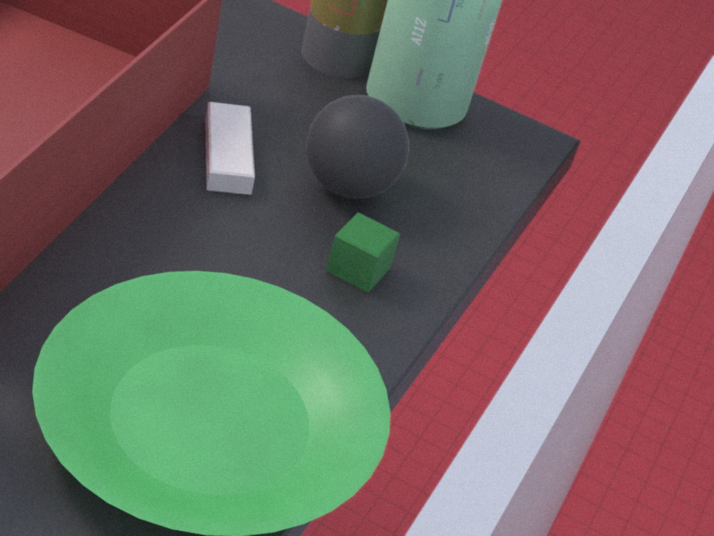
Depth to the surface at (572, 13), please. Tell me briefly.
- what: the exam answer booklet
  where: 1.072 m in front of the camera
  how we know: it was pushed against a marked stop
Somewhere near 2.905 m.
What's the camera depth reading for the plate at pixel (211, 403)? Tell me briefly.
0.73 m from the camera.
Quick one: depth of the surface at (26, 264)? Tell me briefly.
Its depth is about 0.787 m.
